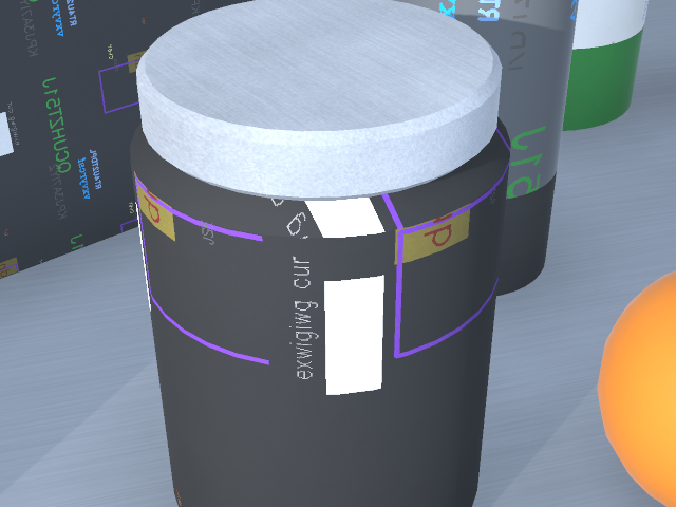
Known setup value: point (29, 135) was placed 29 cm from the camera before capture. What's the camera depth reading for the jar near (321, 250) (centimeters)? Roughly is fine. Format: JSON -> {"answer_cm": 16}
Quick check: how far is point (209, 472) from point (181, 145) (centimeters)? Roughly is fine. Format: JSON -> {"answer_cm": 7}
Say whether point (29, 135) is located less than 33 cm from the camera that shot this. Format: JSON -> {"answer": true}
